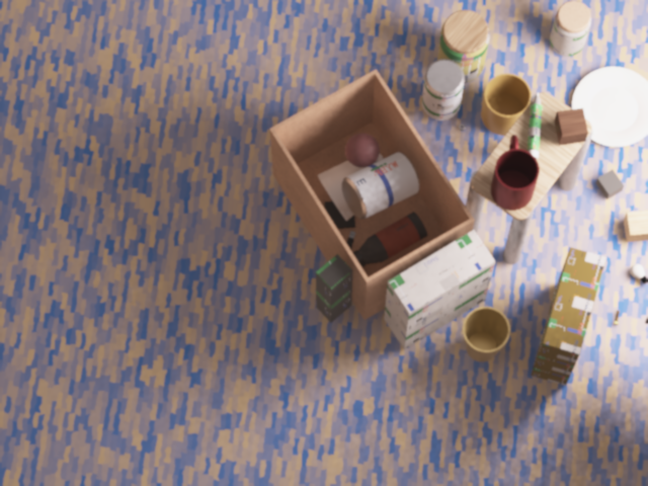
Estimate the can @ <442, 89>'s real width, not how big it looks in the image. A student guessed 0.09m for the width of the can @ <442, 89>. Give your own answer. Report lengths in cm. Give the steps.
Depth ≈ 355.1 cm
Edges: (423, 87), (462, 92)
Apparent span = √((462 − 423)² + (92 − 87)²) = 39 px
Focal length ≈ 2130 px
Actual span = depth × apparent span ÷ focal length = 355.1 × 39 ÷ 2130 = 6.5 cm
